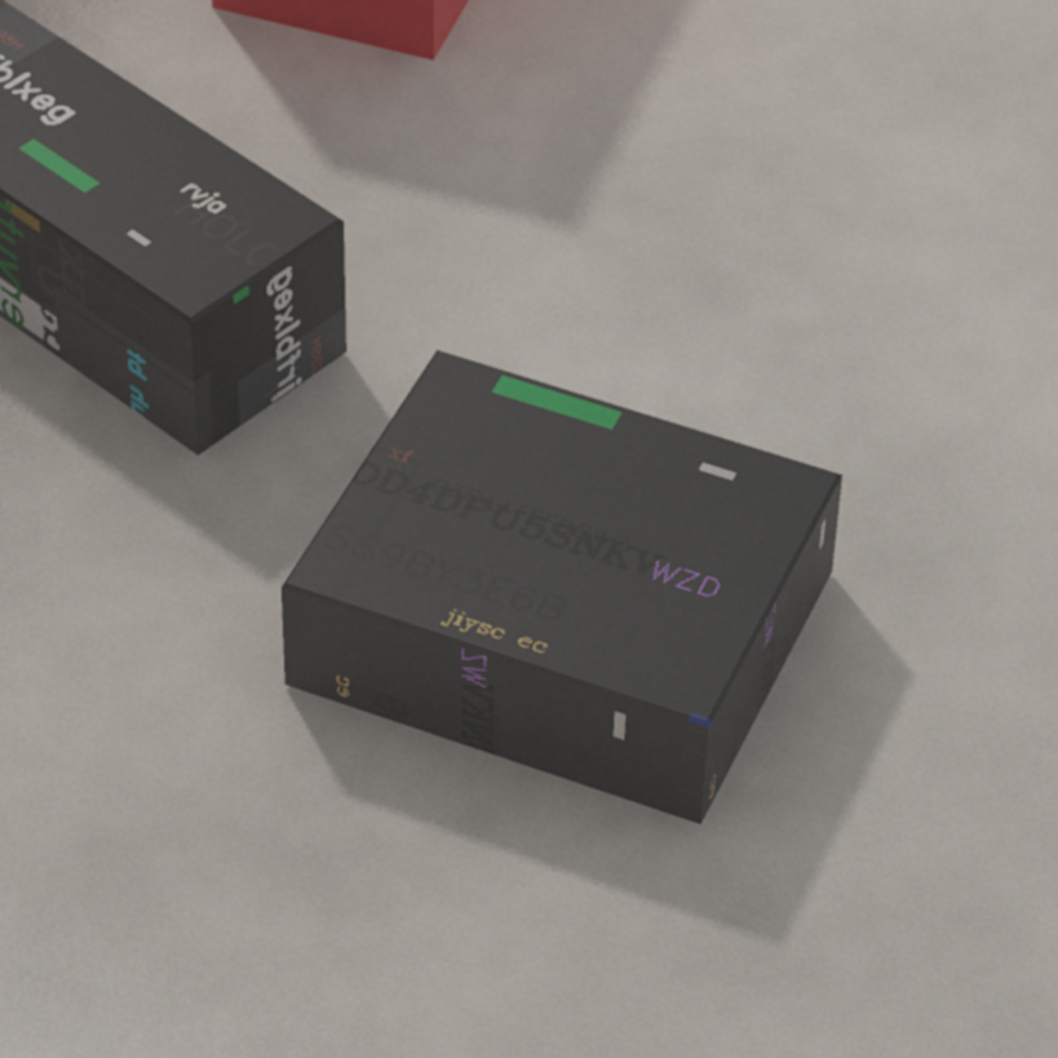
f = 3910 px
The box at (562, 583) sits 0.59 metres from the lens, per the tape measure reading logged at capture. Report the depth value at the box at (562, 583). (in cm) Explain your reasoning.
Depth = 59.0 cm (as stated)
So the depth is 59.0 cm.
